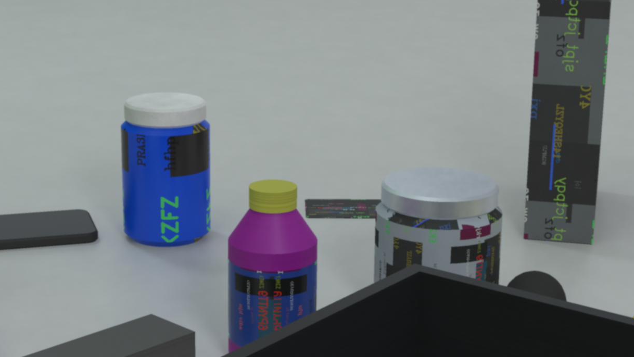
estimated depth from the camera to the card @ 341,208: 1204 mm.
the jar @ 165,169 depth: 1077 mm.
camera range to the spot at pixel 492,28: 2106 mm.
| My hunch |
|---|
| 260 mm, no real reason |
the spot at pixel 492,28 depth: 2106 mm.
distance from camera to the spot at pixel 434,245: 907 mm.
